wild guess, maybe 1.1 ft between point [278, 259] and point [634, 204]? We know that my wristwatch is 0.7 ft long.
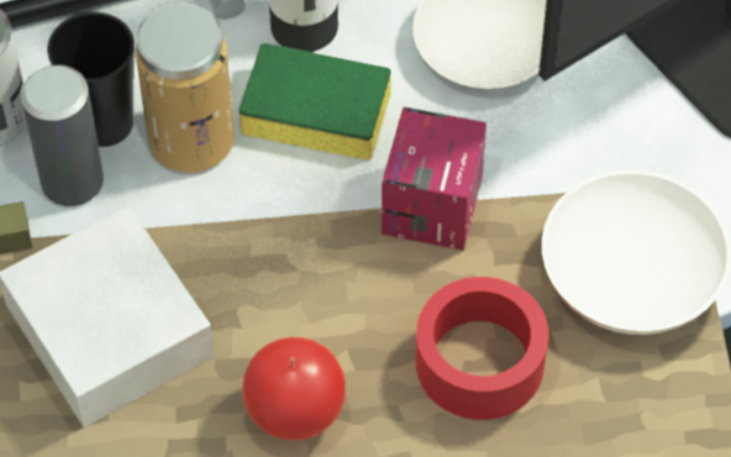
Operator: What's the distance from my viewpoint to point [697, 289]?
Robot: 6 ft
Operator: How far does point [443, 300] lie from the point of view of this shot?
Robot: 5.8 ft
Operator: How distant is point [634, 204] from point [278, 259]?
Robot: 1 ft
